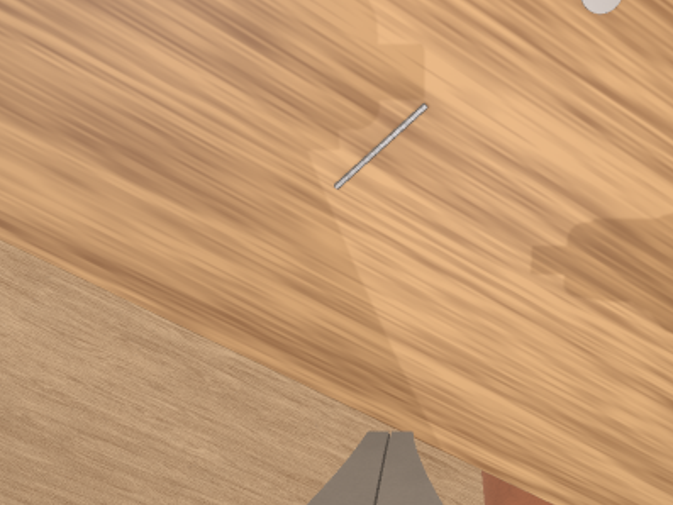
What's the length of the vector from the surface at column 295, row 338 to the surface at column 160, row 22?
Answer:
about 6.8 inches
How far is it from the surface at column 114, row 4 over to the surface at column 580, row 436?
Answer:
about 13.5 inches
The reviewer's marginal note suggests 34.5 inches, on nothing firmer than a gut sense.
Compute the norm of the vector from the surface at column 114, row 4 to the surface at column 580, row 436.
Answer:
about 13.5 inches
